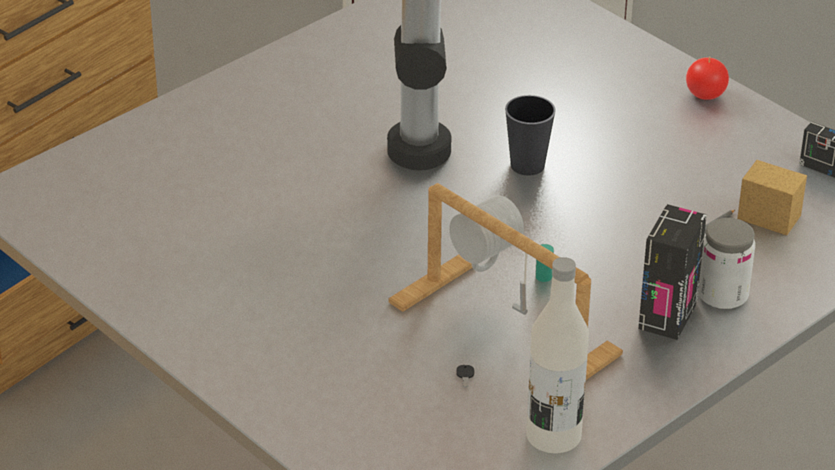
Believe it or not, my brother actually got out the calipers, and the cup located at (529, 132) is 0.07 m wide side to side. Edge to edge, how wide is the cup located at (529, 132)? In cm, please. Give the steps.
True size ≈ 7.0 cm (given)
So the width is 7.0 cm.
